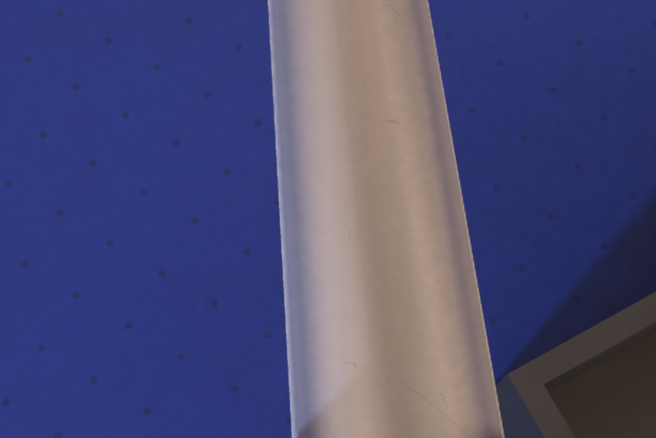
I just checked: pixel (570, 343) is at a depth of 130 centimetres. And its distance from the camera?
130 centimetres, as you mentioned.

